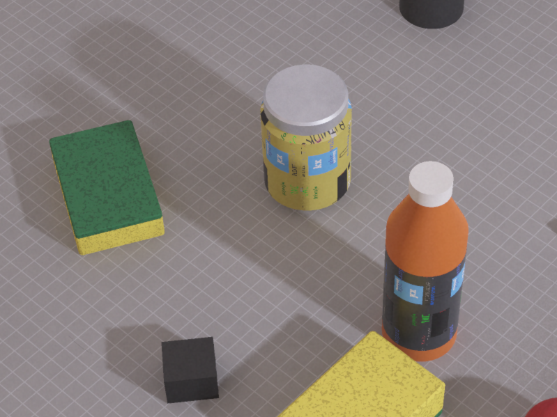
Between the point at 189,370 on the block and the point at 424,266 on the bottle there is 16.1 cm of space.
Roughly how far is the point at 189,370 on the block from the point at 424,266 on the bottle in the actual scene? Based on your figure, 16.1 cm.
